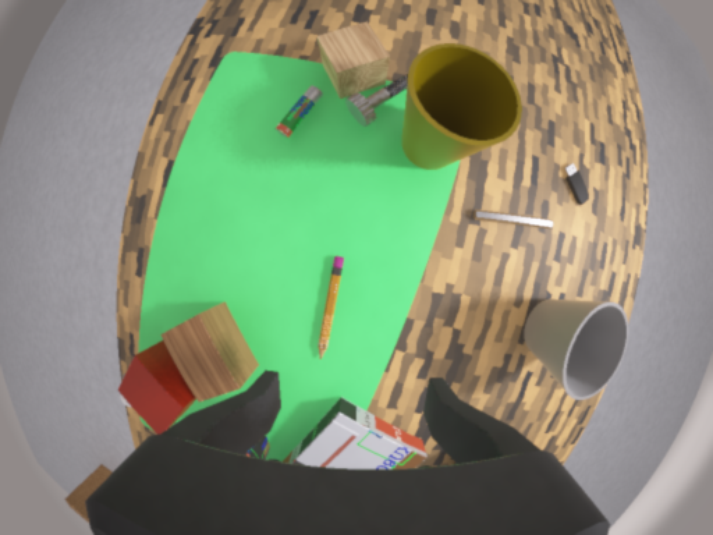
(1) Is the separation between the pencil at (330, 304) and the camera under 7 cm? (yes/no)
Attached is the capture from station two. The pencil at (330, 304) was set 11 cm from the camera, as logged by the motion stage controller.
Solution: No.
